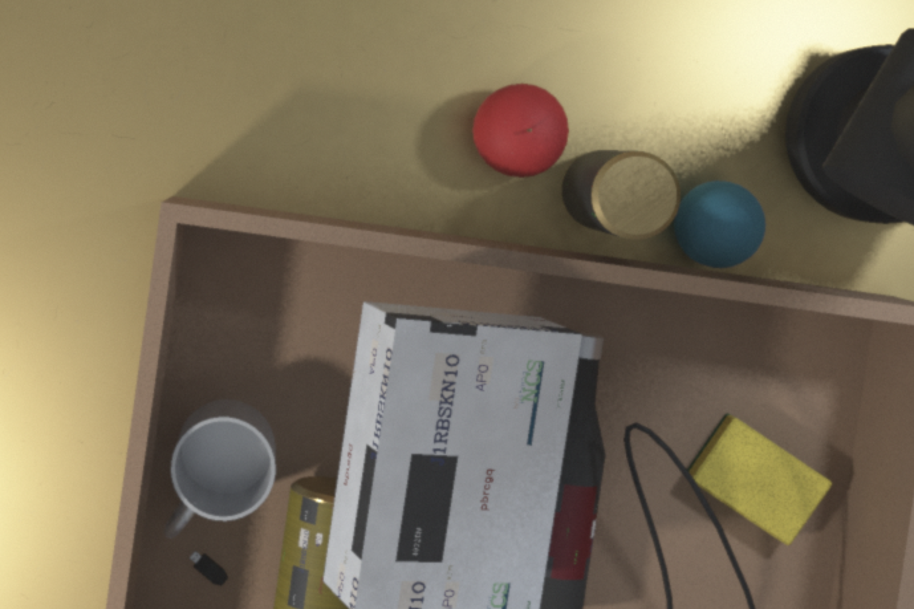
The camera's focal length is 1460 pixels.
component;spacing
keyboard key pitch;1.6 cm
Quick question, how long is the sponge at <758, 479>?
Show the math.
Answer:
Depth ≈ 118.0 cm
Endpoints: (704, 443), (810, 514)
Size in the image = √((810 - 704)² + (514 - 443)²) = 128 px
Real size = depth · size in the image / focal length = 118.0 · 128 / 1460 = 10.3 cm
